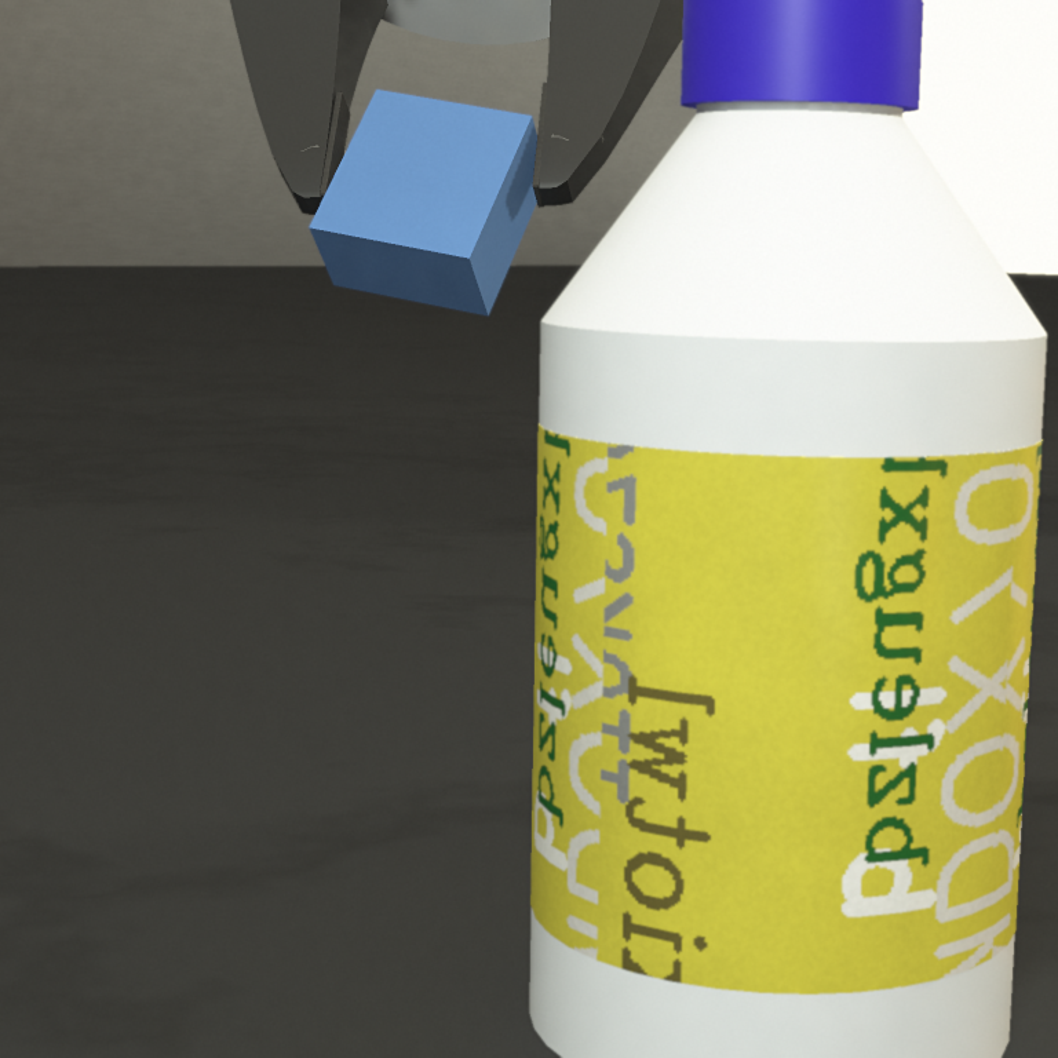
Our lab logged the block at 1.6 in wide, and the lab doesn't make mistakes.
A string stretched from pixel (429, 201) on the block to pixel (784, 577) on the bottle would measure 6.6 in.
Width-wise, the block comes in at 1.6 in.
